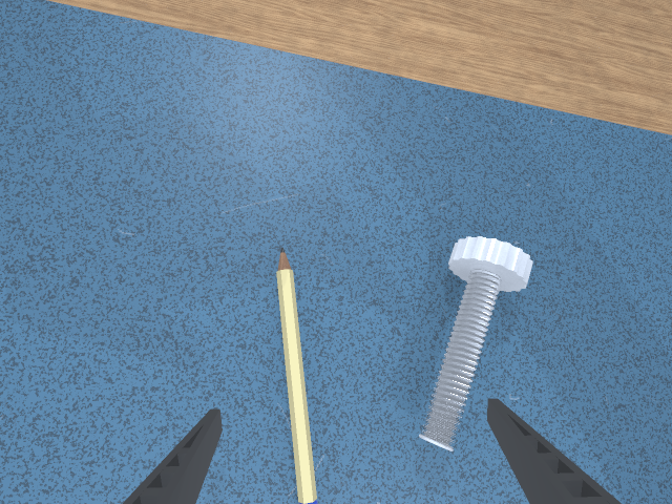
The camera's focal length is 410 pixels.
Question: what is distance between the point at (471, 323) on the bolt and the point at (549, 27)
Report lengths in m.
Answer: 1.765

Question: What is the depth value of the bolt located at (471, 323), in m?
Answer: 0.191

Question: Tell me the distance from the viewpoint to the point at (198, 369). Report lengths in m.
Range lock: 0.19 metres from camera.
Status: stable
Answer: 0.19

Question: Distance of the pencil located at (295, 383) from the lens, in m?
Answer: 0.188

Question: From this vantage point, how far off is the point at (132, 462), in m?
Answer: 0.177

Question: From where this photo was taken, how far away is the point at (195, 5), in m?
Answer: 1.311

